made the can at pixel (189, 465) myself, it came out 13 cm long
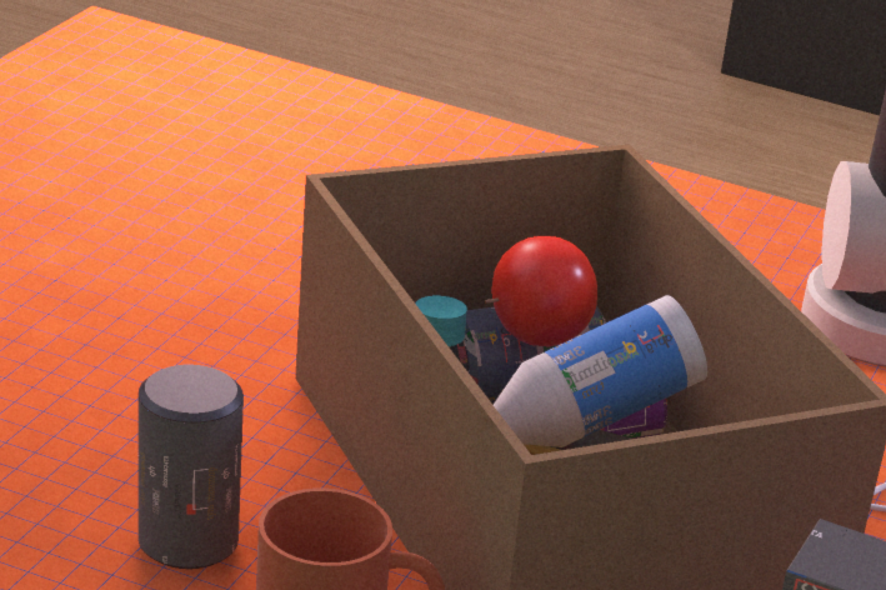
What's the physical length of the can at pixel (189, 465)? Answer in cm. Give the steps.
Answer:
Physical size = 13.0 cm (your figure)
There's nothing to calculate: the length is 13.0 cm.
